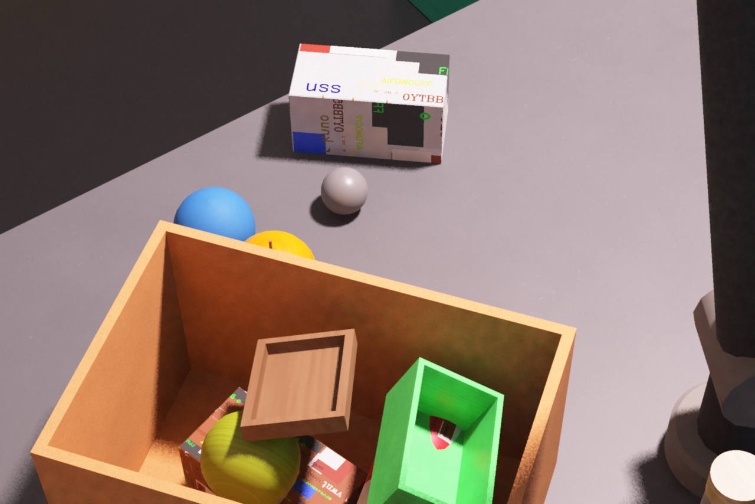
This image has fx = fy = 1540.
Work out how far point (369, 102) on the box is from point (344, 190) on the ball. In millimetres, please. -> 79
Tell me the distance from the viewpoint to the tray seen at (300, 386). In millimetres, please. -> 1028
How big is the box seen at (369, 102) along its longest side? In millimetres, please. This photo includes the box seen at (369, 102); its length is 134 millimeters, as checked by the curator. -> 134
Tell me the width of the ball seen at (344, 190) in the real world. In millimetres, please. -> 39
